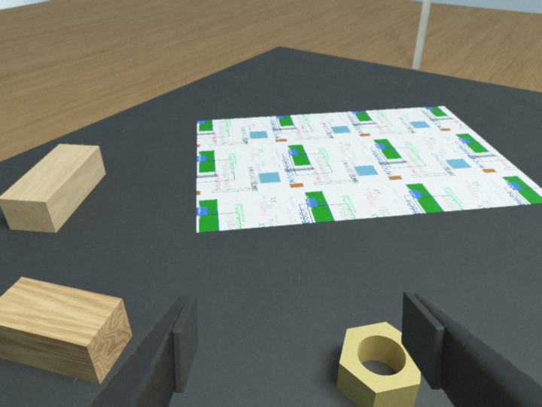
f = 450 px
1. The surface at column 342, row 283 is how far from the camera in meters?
Approximately 0.299 m
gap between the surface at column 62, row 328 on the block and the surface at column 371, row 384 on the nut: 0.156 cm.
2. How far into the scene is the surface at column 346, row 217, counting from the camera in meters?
Approximately 0.36 m
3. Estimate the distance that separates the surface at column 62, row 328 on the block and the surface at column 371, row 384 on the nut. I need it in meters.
That 0.156 cm doesn't fit this picture. I'd estimate 0.156 m.
